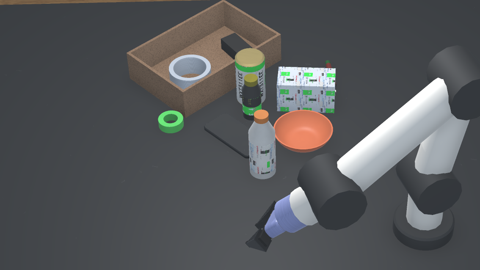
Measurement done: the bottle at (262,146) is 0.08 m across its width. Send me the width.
0.08 m.
